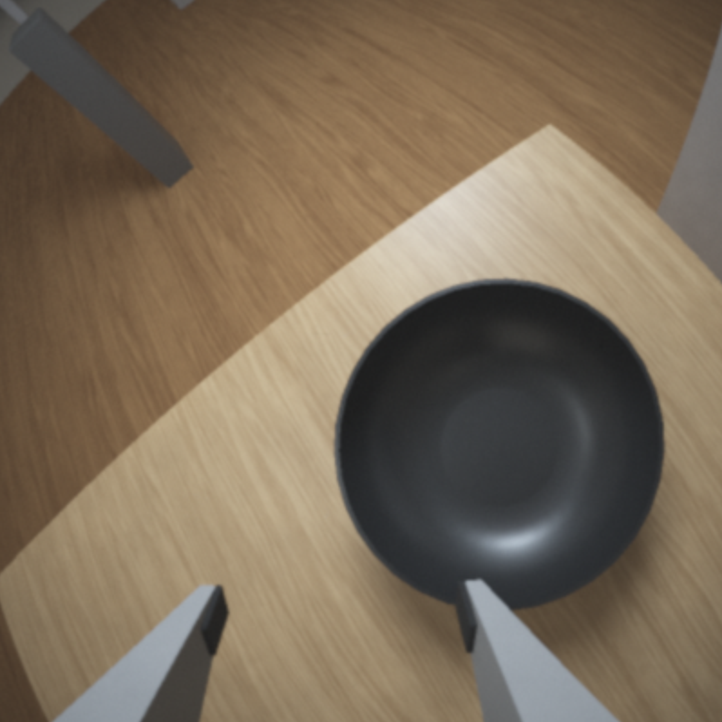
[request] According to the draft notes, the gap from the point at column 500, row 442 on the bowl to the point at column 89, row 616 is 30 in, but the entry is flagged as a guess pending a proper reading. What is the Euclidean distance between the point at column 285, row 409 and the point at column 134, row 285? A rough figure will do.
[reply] approx. 50 in
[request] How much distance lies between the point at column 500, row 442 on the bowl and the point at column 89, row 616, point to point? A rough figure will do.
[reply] approx. 15 in
